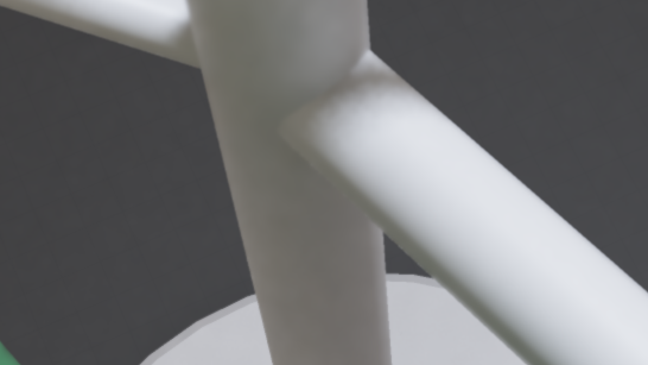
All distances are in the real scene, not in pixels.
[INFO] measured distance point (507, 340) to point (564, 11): 35.7 centimetres
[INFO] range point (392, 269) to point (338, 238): 27.5 centimetres
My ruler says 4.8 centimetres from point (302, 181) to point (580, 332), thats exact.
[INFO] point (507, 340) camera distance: 20.4 centimetres
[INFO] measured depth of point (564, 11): 55.5 centimetres
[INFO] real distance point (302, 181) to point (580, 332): 4.8 centimetres
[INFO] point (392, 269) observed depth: 53 centimetres
